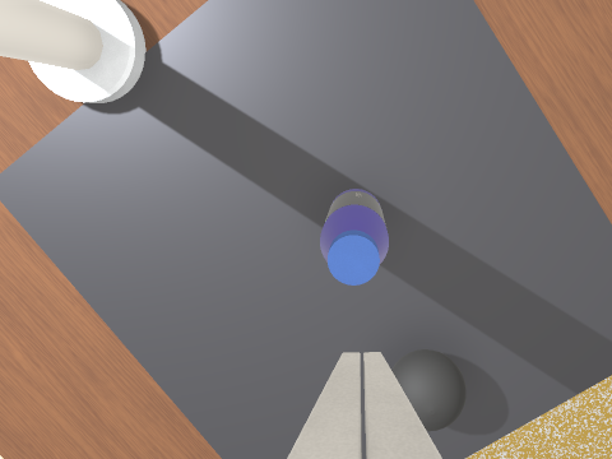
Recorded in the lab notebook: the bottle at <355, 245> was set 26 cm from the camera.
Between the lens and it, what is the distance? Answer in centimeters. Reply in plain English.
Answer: The bottle at <355, 245> sits 26 cm from the camera.
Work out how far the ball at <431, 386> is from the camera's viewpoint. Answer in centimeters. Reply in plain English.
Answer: Relative to the camera, the ball at <431, 386> sits at a depth of 36 cm.
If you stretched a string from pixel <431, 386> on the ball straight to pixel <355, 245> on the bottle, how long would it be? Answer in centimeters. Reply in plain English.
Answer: From pixel <431, 386> on the ball to pixel <355, 245> on the bottle it is 17 cm.
